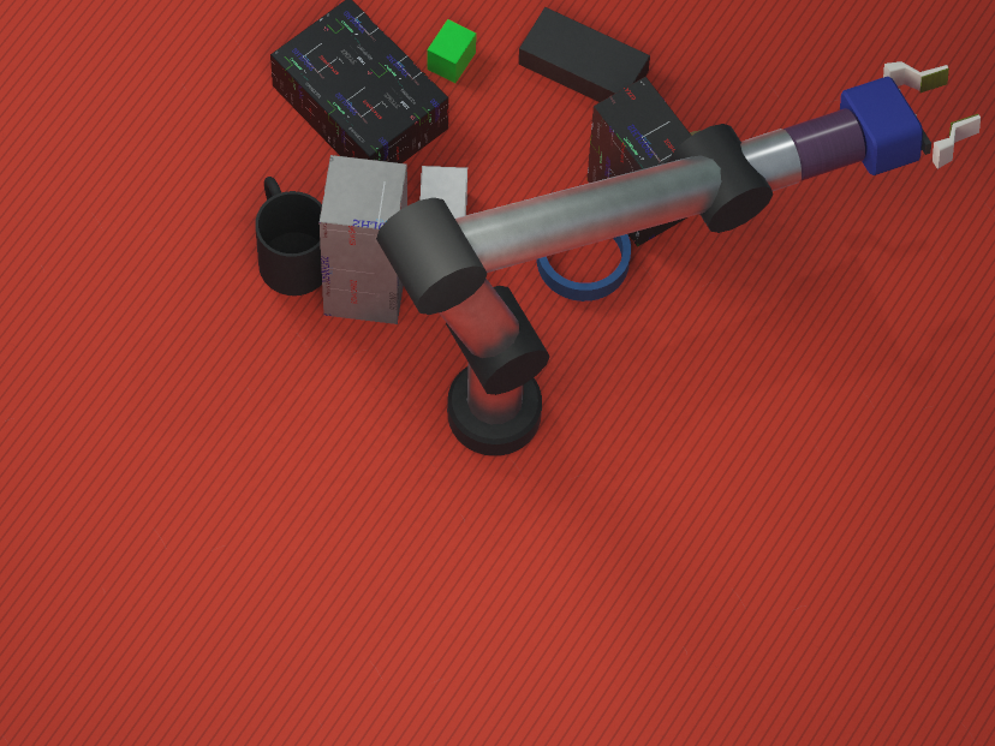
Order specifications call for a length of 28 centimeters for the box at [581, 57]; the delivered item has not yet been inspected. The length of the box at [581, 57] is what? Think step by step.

Distance ≈ 361.0 cm
Opposite edges: (528, 34), (633, 82)
Span in pixels = √((633 - 528)² + (82 - 34)²) = 115 px
Focal length ≈ 3610 px
Real span = distance × span in pixels / focal length = 361.0 × 115 / 3610 = 11.5 cm
